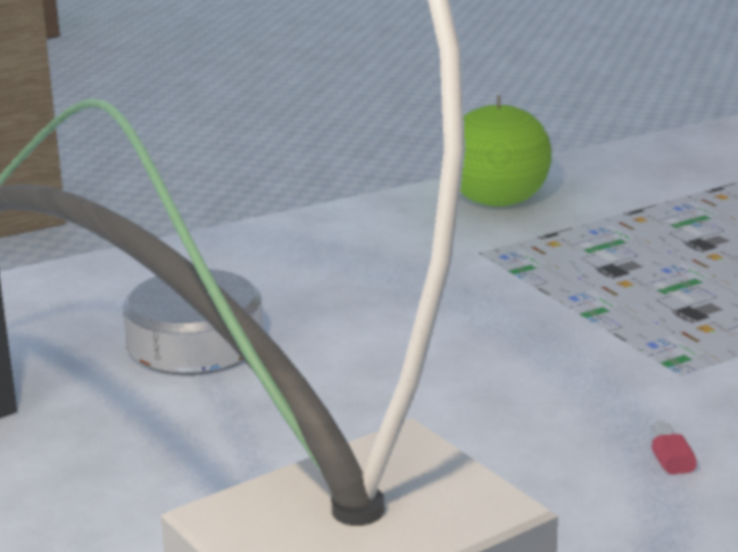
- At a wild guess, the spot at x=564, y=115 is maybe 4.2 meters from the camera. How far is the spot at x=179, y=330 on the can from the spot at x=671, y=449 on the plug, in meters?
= 0.292
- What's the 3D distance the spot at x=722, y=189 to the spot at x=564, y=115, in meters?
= 2.046
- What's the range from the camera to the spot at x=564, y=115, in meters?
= 3.205
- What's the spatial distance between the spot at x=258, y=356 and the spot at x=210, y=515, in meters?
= 0.058
